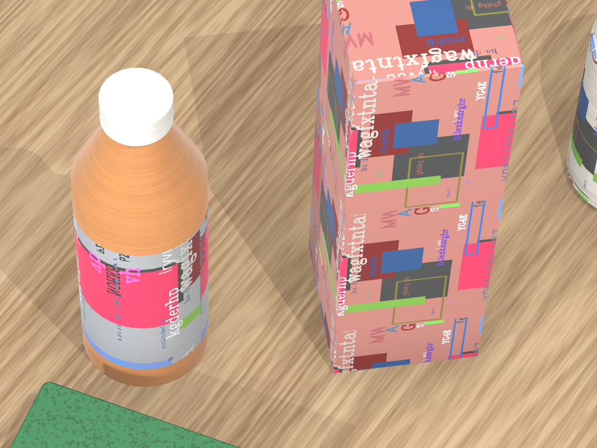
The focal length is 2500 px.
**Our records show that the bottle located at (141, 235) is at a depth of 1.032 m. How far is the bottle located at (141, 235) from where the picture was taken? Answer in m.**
1.032 meters

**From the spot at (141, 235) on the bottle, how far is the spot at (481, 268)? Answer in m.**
0.154 meters

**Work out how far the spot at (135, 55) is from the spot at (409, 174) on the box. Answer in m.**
0.264 meters

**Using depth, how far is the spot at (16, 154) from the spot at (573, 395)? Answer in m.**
0.292 meters

